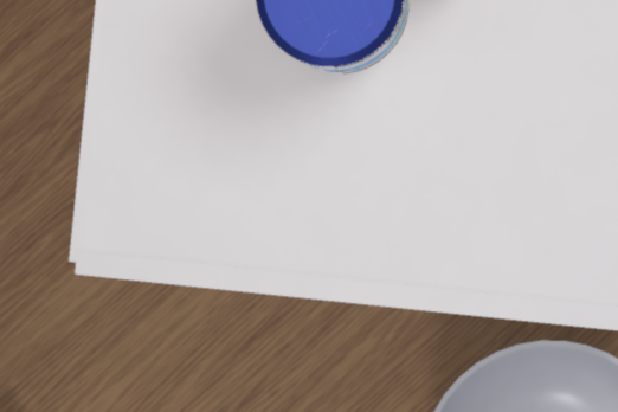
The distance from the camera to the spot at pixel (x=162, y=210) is 164 centimetres.
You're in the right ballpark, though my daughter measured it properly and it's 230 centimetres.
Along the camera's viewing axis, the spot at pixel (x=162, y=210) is 230 centimetres out.
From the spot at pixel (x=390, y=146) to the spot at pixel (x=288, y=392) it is 58 centimetres.
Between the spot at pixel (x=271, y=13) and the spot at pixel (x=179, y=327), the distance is 76 centimetres.
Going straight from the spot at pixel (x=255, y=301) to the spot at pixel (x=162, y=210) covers 55 centimetres.
